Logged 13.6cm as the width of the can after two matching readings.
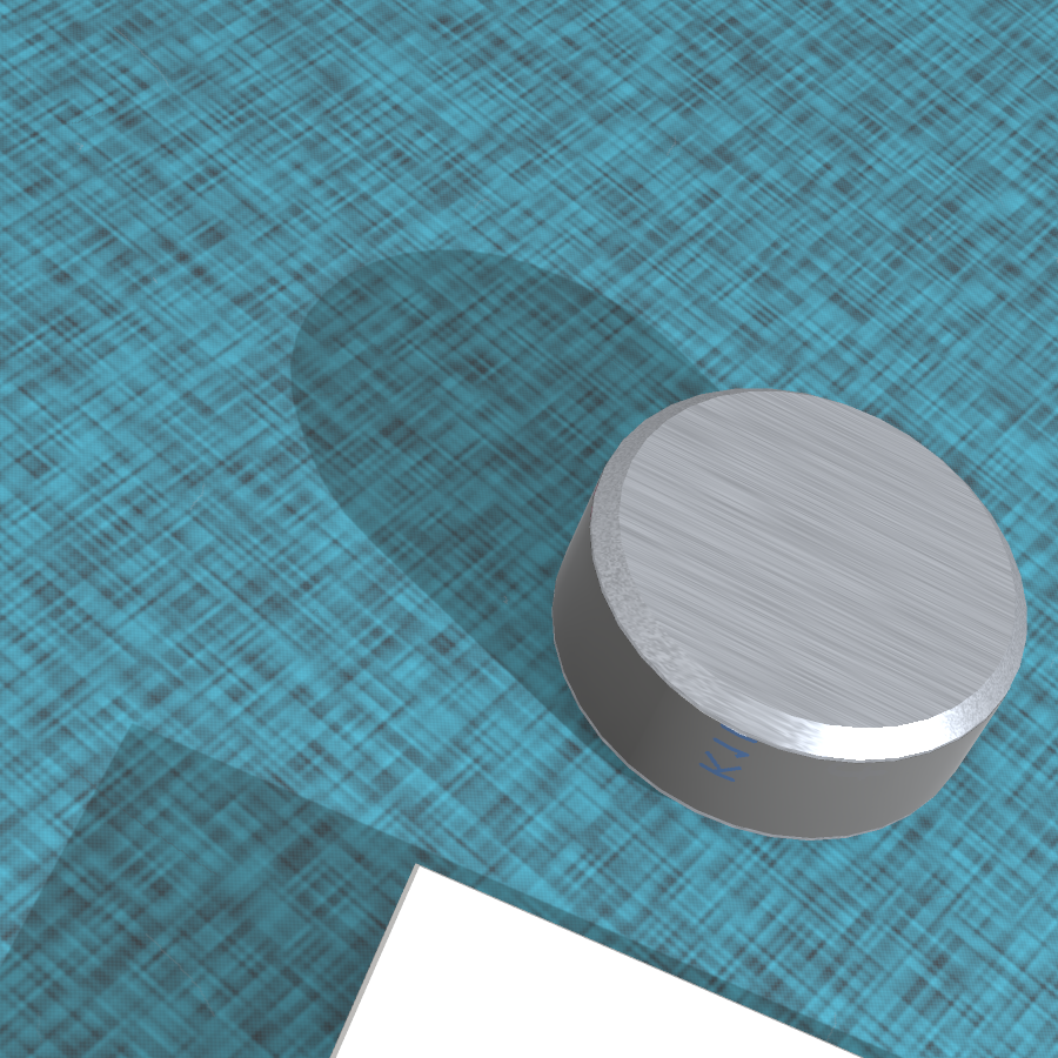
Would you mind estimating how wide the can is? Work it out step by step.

Actual size: about 13.6 cm (as stated)
Answer: 13.6 cm
